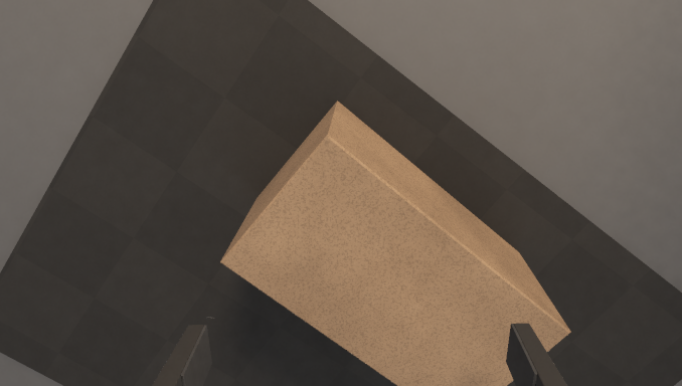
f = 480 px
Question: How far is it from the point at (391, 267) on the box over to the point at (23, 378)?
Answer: ~26.8 cm.

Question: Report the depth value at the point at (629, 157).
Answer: ~24.9 cm.

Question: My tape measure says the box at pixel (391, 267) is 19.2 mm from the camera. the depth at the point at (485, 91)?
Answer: ~24 cm.

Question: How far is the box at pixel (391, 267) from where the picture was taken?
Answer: It looks closer to 19.2 cm, so I'd double-check that 19.2 mm.

